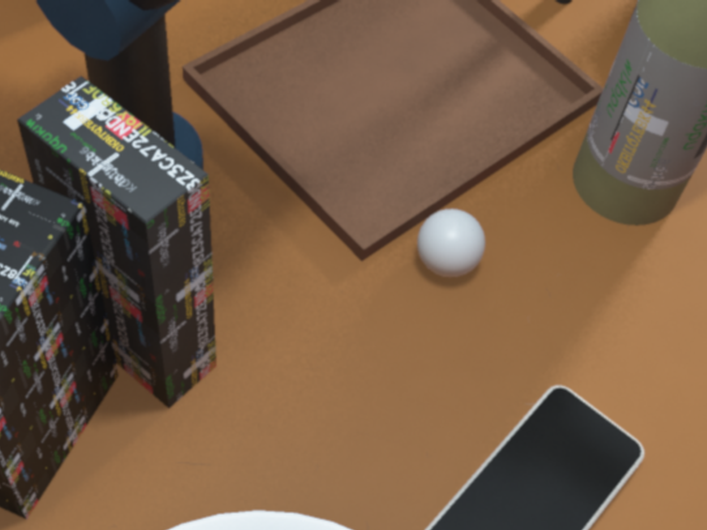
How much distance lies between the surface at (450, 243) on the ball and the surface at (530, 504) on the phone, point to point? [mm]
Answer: 165
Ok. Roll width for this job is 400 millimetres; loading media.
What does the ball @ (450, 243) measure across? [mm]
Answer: 41
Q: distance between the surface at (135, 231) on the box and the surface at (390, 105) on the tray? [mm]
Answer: 321
